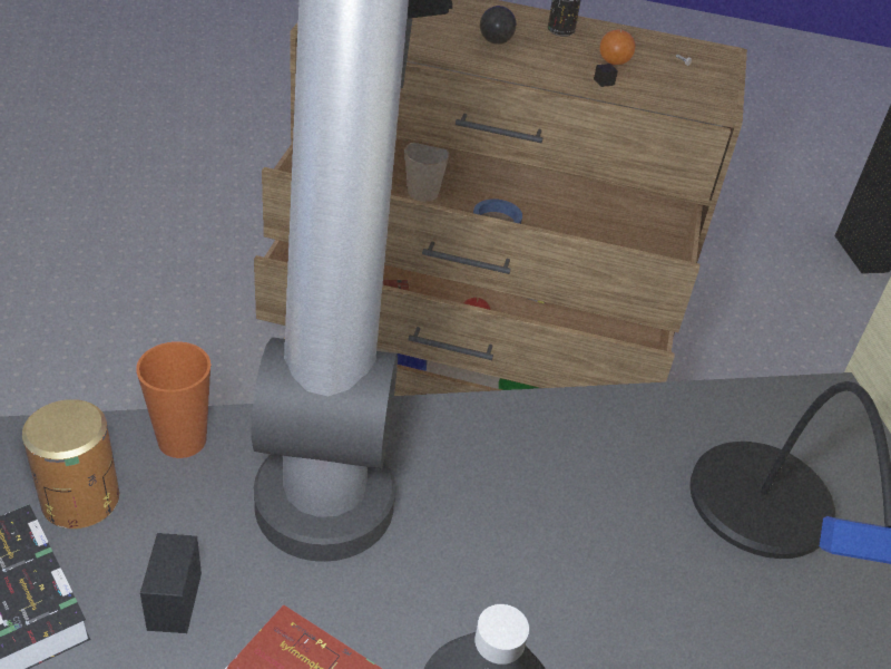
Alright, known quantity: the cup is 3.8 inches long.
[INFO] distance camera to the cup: 32.3 inches
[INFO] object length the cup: 3.8 inches
